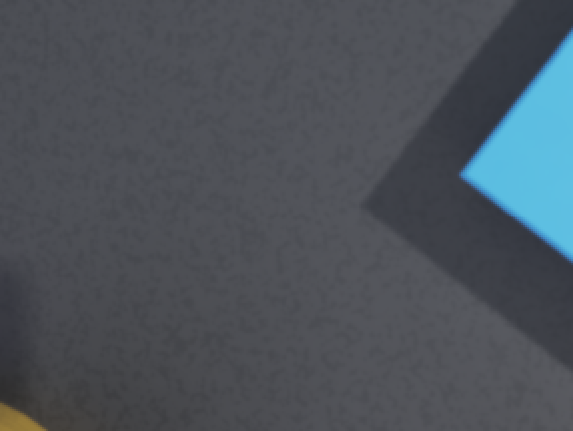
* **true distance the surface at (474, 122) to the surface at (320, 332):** 44 mm.
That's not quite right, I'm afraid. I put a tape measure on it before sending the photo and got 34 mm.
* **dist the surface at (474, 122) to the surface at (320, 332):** 34 mm.
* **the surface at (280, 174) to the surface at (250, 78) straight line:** 13 mm.
